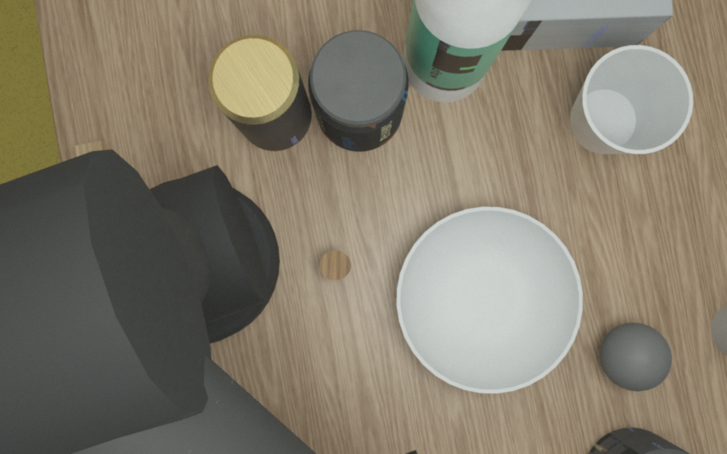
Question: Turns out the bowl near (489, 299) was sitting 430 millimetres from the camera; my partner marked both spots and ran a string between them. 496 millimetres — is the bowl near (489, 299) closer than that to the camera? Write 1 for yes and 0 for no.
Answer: 1

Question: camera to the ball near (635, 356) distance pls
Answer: 391 millimetres

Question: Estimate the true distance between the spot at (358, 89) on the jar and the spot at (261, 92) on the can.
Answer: 52 millimetres

